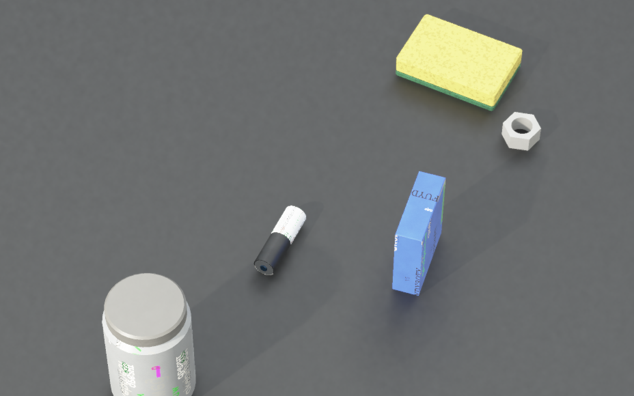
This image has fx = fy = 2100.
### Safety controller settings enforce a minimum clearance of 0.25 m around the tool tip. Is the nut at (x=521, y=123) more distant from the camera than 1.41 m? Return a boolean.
True

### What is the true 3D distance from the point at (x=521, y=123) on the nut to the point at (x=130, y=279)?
0.46 m

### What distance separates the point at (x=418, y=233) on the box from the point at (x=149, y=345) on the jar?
0.27 m

